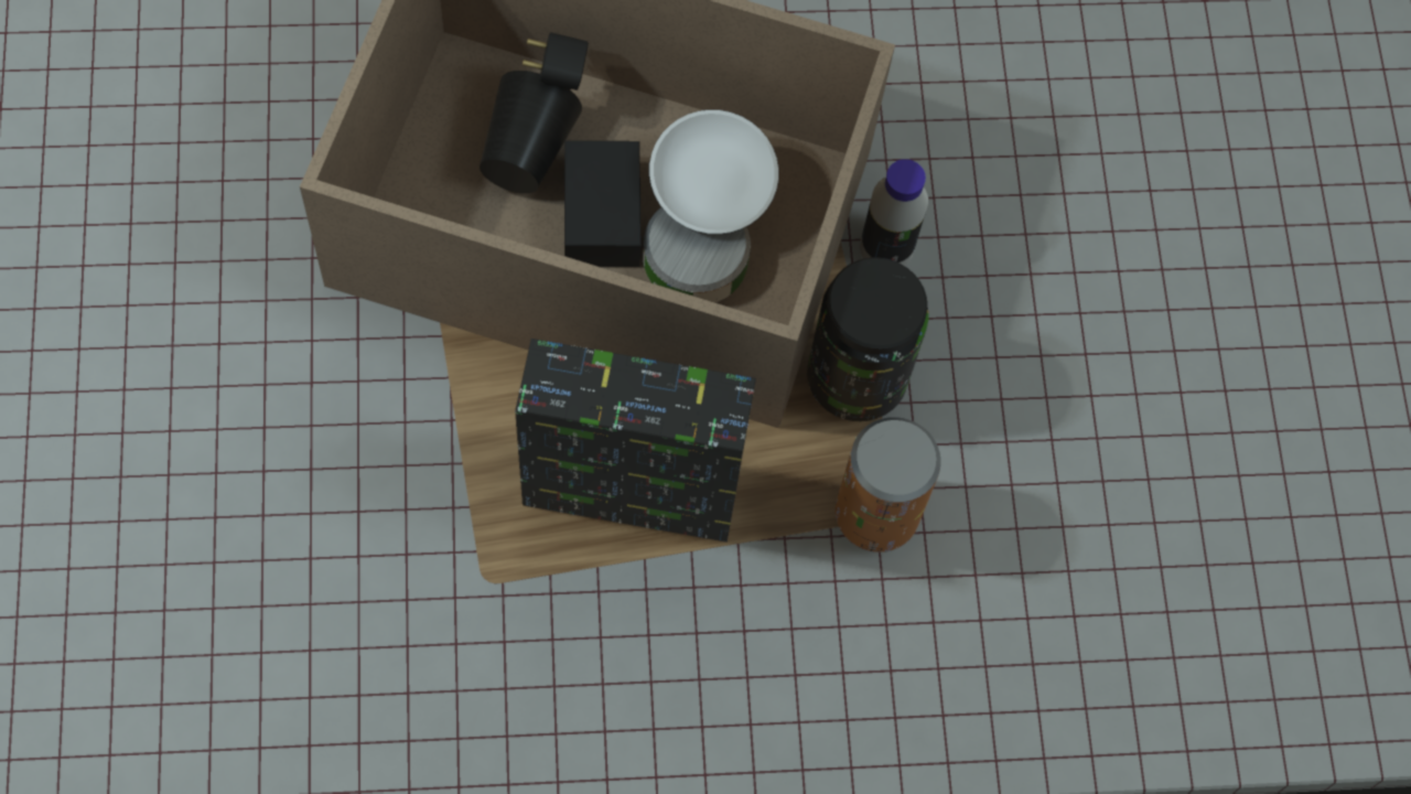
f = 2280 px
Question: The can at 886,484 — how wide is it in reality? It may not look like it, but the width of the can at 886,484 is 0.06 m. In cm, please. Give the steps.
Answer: Actual size = 6.0 cm (as stated)
Answer: 6.0 cm
